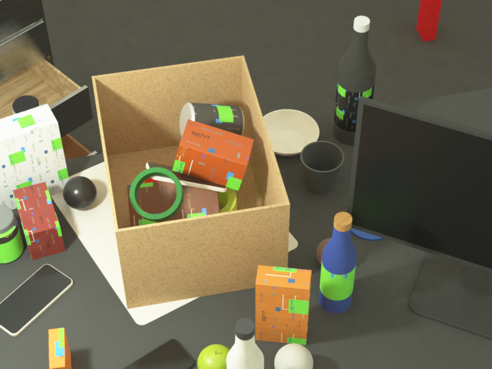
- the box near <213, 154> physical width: 0.13 m.
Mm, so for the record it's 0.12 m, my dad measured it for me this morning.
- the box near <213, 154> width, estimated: 0.12 m.
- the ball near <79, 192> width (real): 0.06 m.
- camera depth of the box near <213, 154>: 1.72 m.
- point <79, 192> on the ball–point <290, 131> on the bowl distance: 0.45 m.
